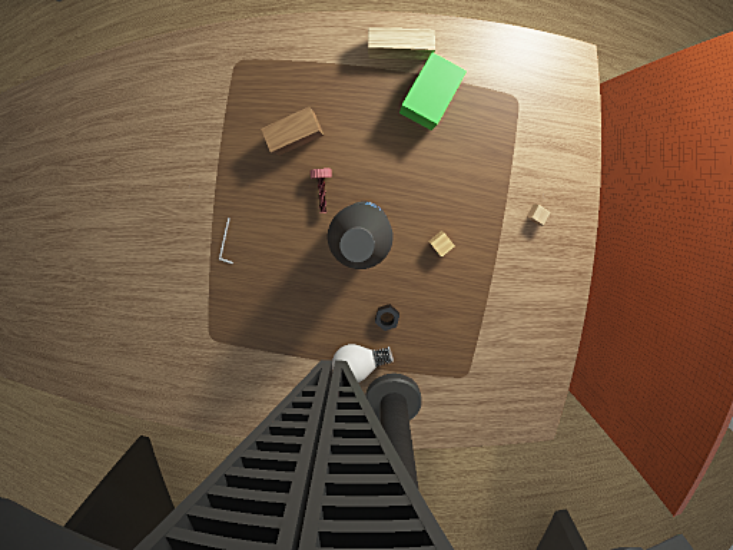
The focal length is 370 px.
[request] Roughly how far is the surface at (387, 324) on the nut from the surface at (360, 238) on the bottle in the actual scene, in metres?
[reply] 0.241
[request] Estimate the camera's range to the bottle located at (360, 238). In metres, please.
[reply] 0.319
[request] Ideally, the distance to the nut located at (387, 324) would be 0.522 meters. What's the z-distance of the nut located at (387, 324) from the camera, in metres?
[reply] 0.533
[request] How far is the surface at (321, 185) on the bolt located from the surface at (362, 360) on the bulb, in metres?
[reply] 0.248
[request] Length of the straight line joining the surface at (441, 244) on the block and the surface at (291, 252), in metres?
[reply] 0.214
